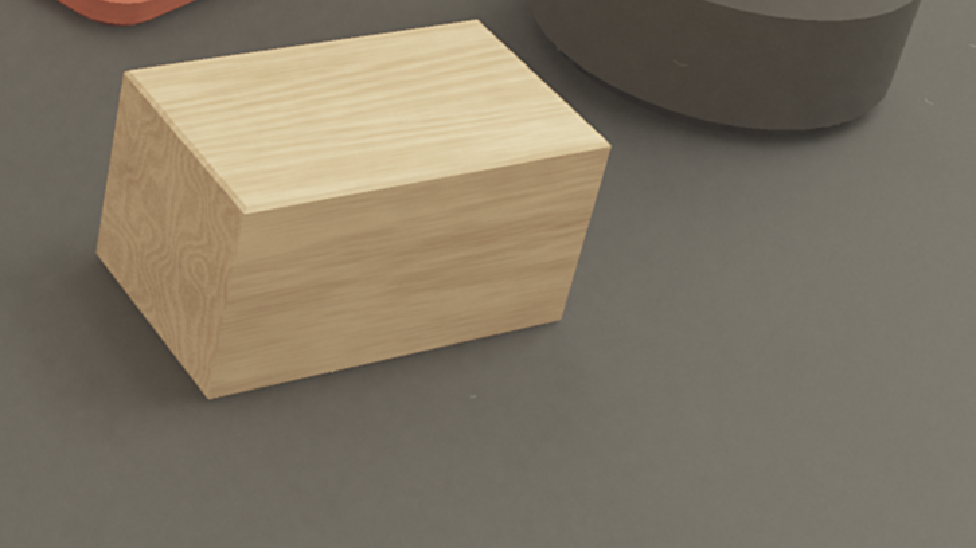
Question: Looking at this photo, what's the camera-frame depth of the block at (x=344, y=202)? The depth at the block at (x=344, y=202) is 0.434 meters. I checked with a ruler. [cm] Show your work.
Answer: Depth = 43.4 cm (as stated)
So the depth is 43.4 cm.
